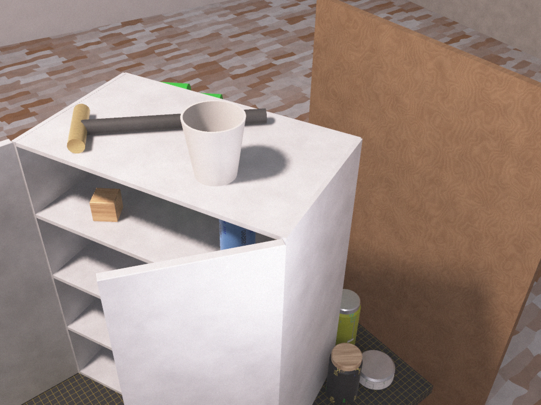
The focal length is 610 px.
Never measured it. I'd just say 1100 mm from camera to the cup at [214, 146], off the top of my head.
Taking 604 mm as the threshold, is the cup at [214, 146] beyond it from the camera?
Yes.
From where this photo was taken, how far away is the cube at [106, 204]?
About 1011 mm.
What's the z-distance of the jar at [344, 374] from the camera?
About 1202 mm.
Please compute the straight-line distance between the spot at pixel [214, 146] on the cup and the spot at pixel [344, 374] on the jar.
About 605 mm.
